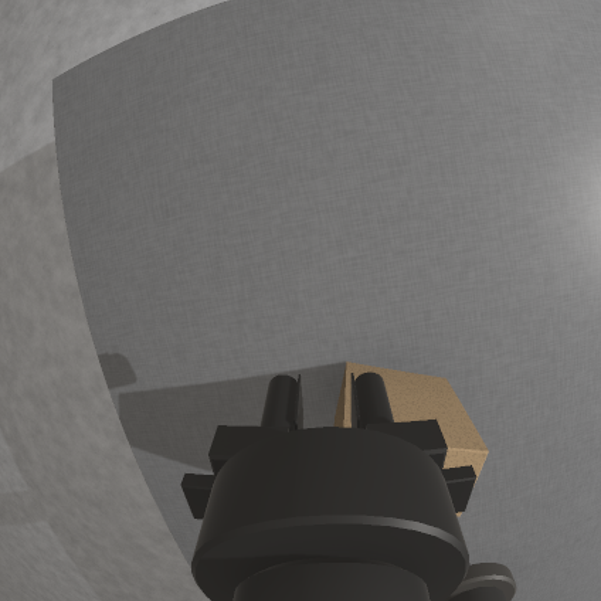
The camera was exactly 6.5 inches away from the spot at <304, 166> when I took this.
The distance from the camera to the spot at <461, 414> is 5.4 inches.
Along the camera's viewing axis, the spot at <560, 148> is 5.7 inches out.
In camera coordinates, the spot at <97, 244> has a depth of 7.3 inches.
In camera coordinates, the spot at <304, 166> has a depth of 6.5 inches.
